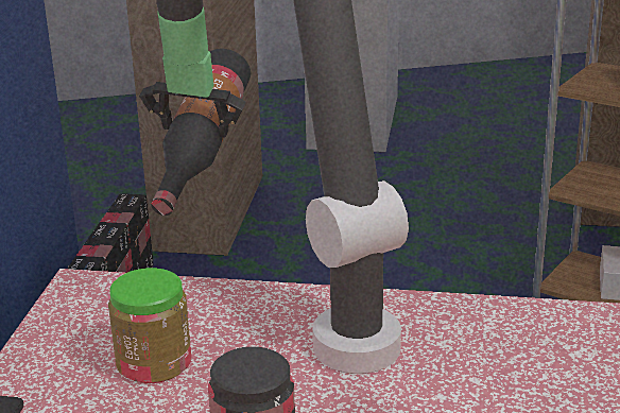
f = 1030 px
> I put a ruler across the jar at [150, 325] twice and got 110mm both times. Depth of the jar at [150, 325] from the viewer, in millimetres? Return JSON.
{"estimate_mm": 1444}
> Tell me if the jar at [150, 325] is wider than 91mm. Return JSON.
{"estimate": true}
